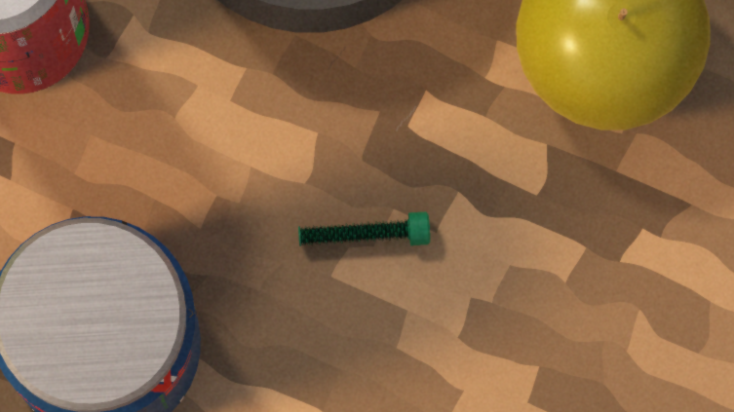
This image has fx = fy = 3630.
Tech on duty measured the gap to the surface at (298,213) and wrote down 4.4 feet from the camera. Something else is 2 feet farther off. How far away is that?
6.4 feet
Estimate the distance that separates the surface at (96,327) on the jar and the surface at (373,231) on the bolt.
0.5 feet
